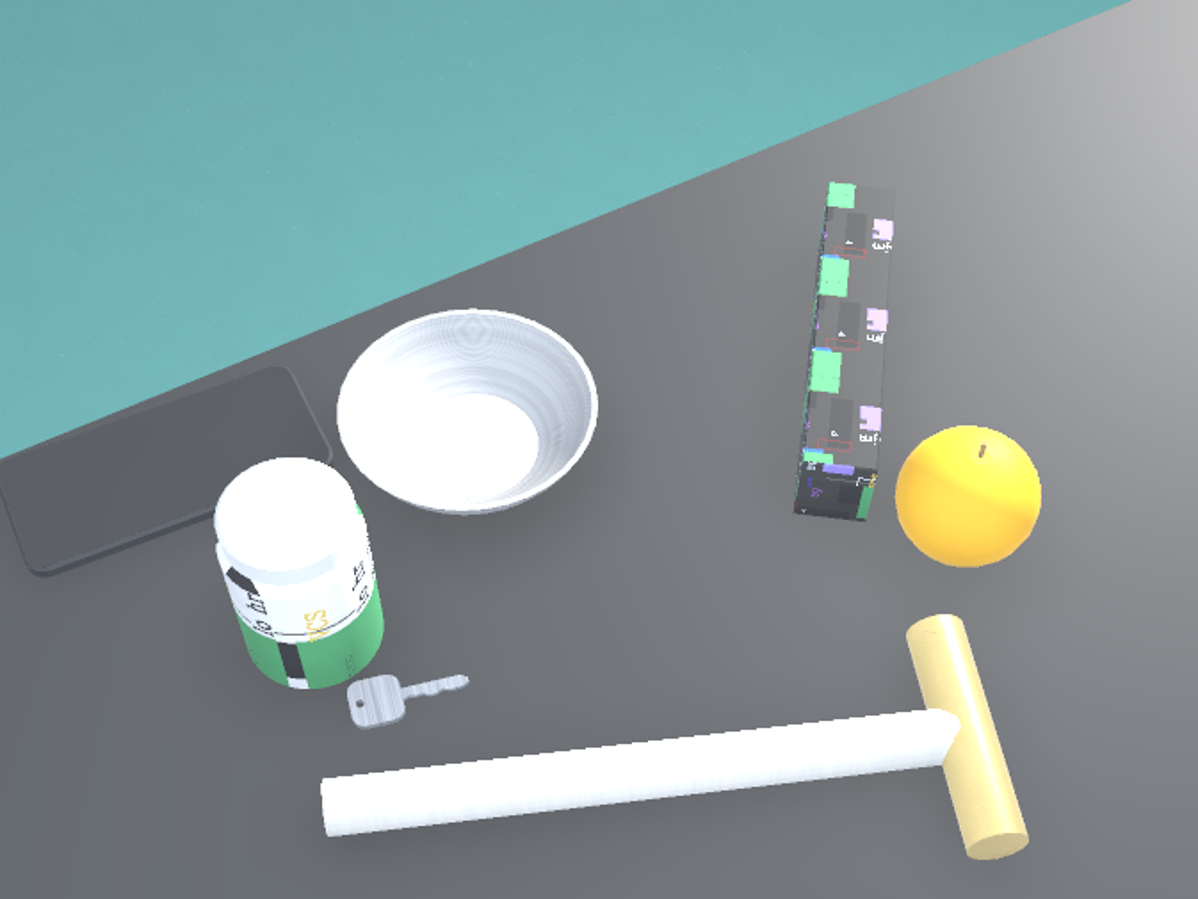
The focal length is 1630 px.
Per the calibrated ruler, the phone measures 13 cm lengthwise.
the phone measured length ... 13 cm
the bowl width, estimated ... 10.6 cm
